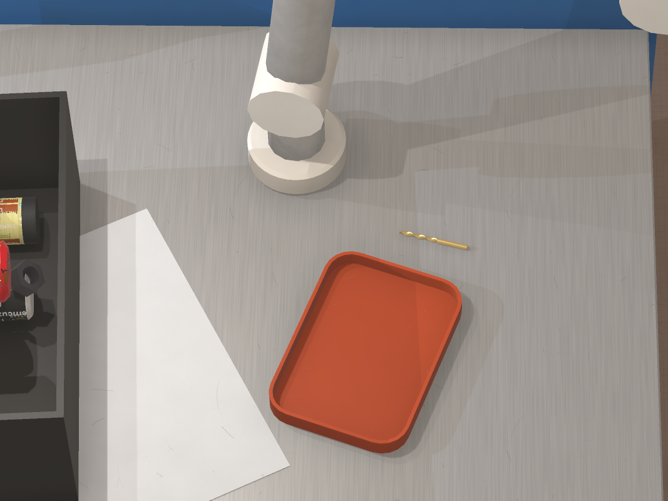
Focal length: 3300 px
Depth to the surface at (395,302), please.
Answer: around 353 cm
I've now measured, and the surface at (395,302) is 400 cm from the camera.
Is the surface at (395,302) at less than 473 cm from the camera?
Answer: yes
